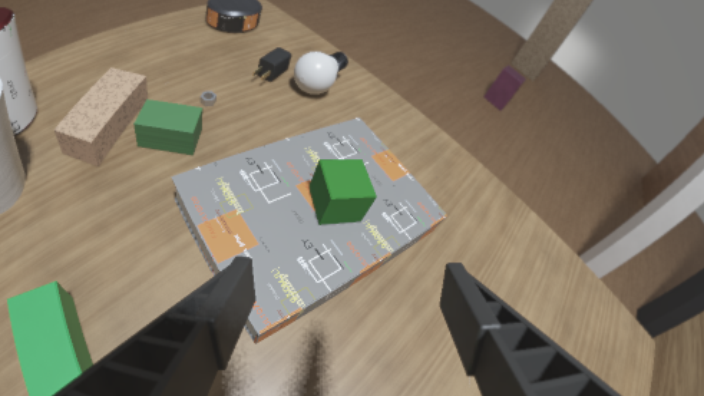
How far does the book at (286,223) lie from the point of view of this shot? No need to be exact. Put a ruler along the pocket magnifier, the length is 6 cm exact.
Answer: About 26 cm
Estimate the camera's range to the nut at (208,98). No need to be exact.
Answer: About 36 cm
